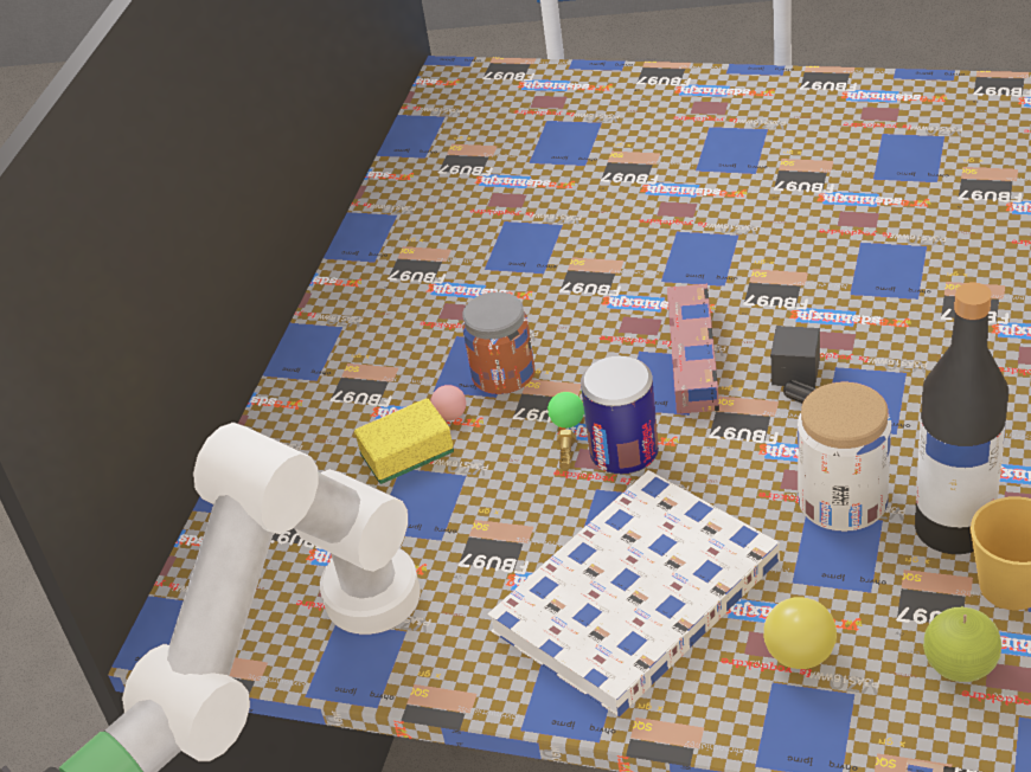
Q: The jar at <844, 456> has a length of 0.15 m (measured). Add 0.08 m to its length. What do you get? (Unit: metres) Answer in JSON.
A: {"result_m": 0.23}
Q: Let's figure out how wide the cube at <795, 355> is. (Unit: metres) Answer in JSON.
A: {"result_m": 0.05}
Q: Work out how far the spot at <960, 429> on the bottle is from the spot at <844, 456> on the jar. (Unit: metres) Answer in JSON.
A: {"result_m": 0.12}
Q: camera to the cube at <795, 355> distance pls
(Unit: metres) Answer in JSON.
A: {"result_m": 1.88}
